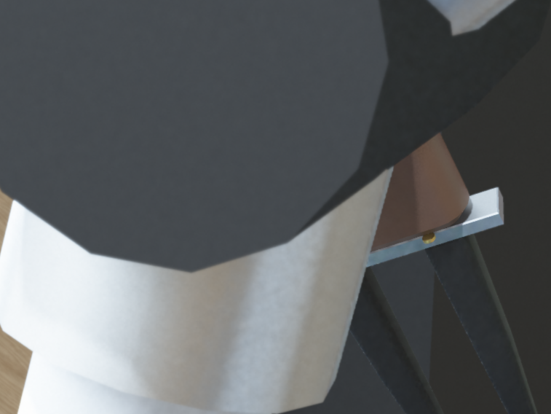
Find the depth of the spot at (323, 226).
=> about 48.7 cm
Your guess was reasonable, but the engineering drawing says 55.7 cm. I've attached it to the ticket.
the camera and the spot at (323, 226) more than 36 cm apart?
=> yes
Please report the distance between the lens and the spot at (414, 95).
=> about 53.3 cm
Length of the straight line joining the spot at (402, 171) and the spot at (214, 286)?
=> about 63.1 cm
